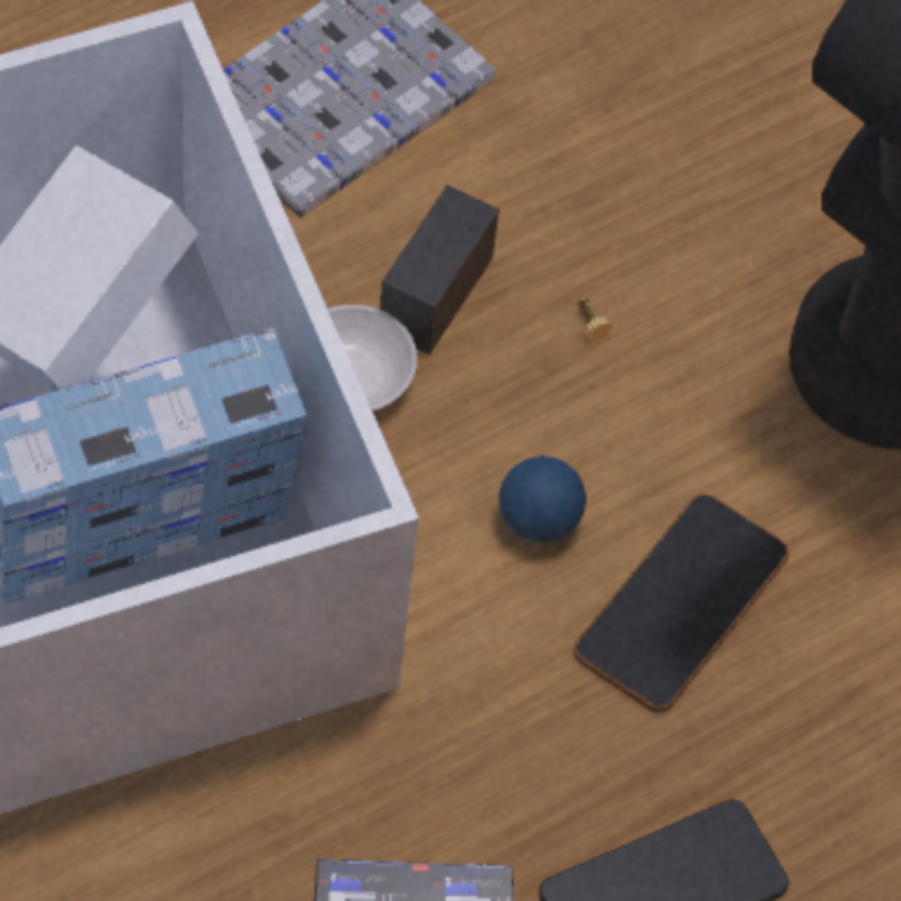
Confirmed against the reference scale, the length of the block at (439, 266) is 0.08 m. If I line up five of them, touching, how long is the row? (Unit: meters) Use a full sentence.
That would be 0.4 m.
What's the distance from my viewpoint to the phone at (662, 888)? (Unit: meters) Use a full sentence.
The camera sees the phone at (662, 888) at a depth of 1.62 m.
